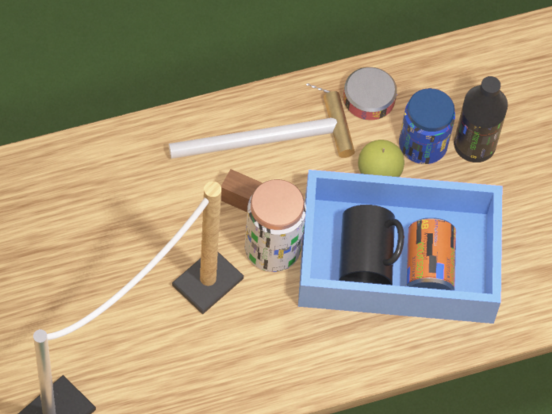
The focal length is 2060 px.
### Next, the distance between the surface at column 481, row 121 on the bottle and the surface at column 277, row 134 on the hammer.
The distance is about 0.33 m.

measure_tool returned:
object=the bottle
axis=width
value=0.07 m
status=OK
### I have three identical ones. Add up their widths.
Going by the figure you gave, it's 0.21 m.

